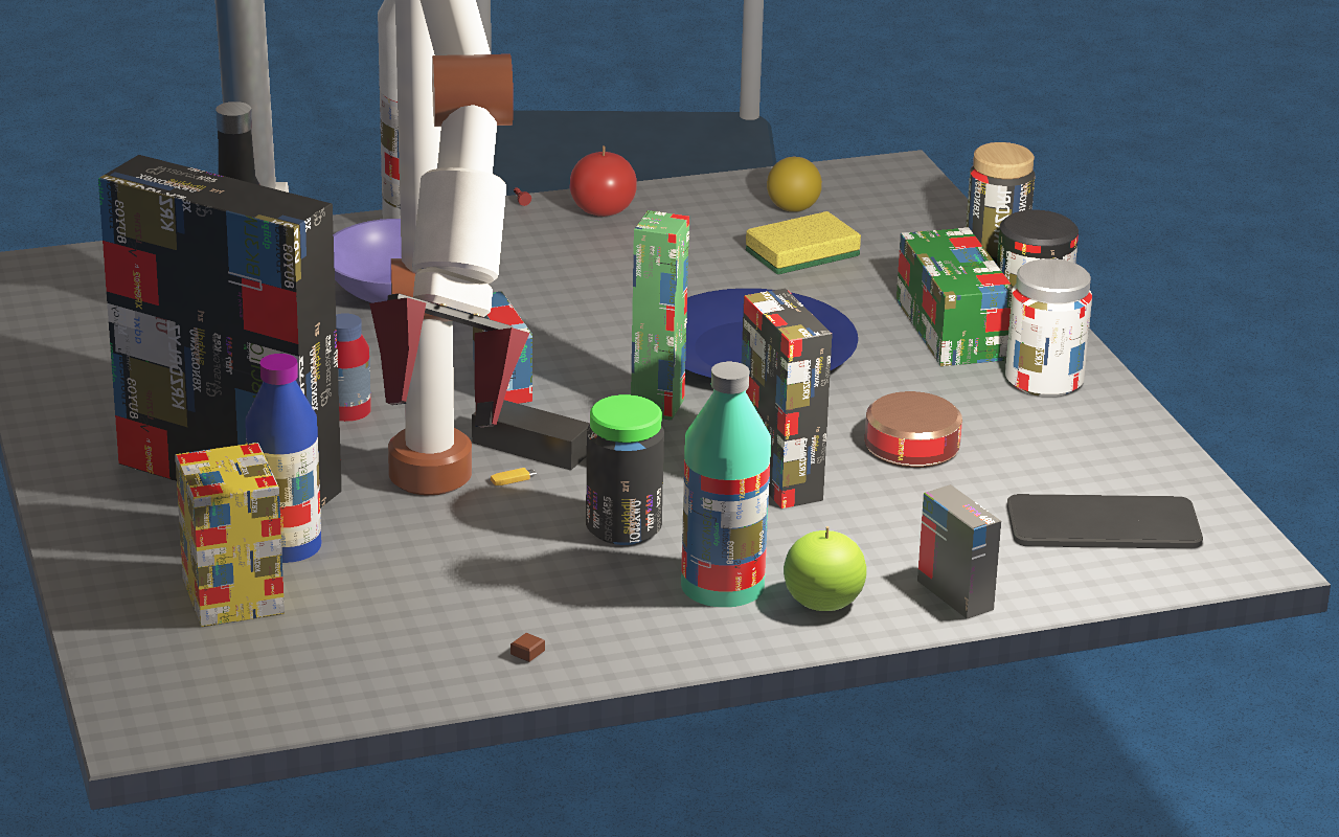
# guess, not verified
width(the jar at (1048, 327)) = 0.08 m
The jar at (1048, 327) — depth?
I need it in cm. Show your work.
Real size ≈ 7.1 cm
Opposite edges: (1010, 324), (1088, 331)
Size in pixels = √((1088 − 1010)² + (331 − 324)²) = 78 px
Focal length ≈ 3110 px
Distance = focal length × real size ÷ size in pixels = 3110 × 7.1 ÷ 78 = 283.1 cm
